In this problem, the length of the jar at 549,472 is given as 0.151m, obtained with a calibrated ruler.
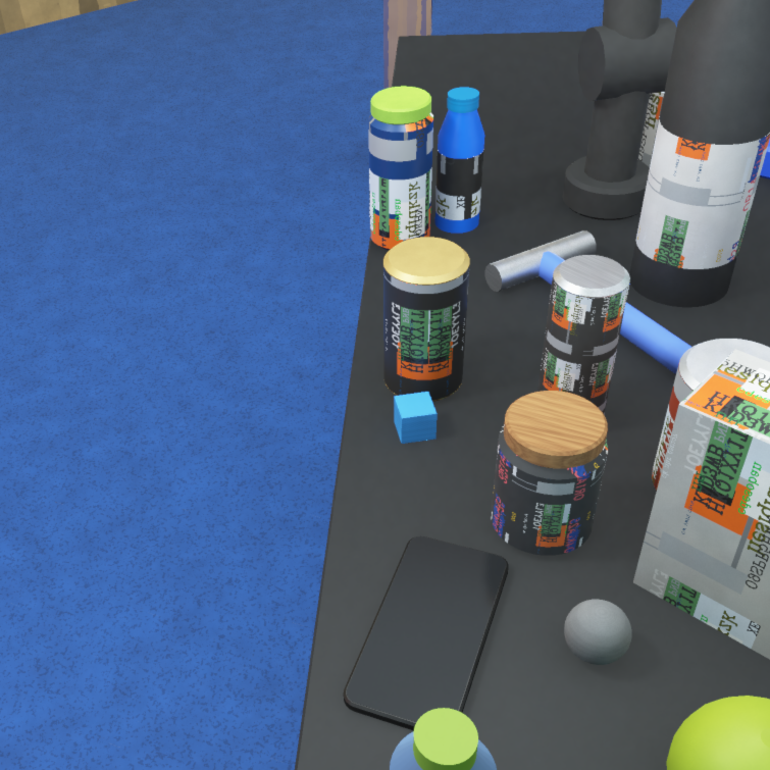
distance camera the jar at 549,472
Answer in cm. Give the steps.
True size ≈ 15.1 cm (from the question)
Endpoints: (531, 553), (563, 392)
Apparent size = sqrt((563 - 531)^2 + (553 - 392)^2) = 164 px
Focal length ≈ 970 px
Distance = focal length * true size / apparent size = 970 * 15.1 / 164 = 89.3 cm
